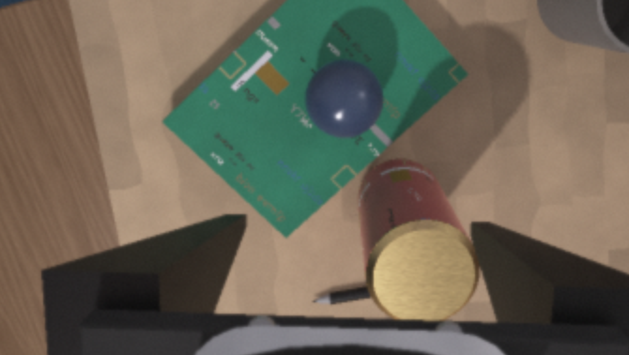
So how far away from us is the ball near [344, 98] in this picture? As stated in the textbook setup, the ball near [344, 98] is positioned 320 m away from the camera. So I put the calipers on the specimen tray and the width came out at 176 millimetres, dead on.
It looks closer to 320 millimetres, so I'd double-check that 320 m.
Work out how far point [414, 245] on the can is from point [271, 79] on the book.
154 millimetres
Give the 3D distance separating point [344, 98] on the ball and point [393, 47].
67 millimetres
